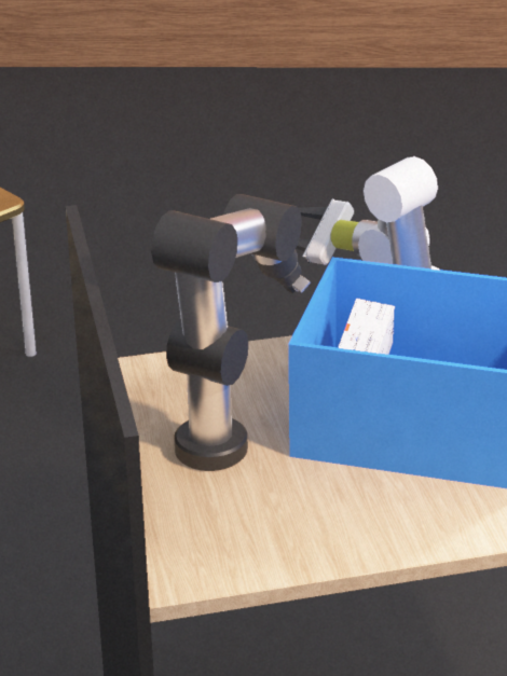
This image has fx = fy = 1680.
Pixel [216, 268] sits 257 cm from the camera.
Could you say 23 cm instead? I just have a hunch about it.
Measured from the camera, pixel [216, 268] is 257 cm away.
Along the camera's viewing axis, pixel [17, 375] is 451 cm out.
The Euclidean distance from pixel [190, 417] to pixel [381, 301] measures 42 cm.
